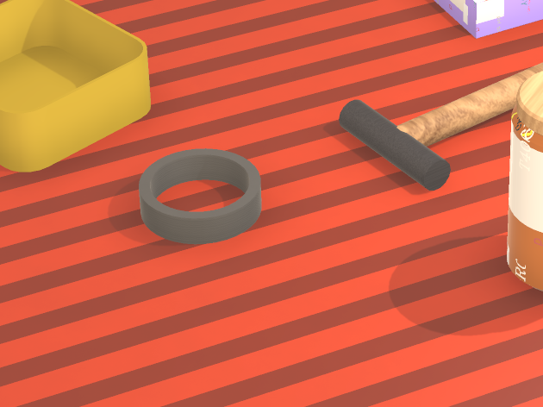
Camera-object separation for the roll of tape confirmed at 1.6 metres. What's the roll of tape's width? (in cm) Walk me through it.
Depth = 160.0 cm (your figure)
Edge pixels: (140, 198), (260, 193)
Size in the image = √((260 - 140)² + (198 - 193)²) = 120 px
Focal length ≈ 2220 px
True size = depth × size in the image / focal length = 160.0 × 120 / 2220 = 8.6 cm
